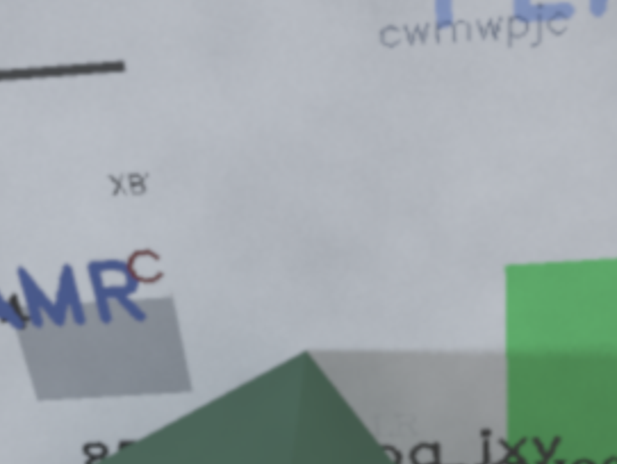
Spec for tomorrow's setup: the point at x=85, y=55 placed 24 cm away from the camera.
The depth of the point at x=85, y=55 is 19 cm.
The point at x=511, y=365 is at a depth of 21 cm.
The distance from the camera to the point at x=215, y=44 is 18 cm.
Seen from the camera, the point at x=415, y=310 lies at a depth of 20 cm.
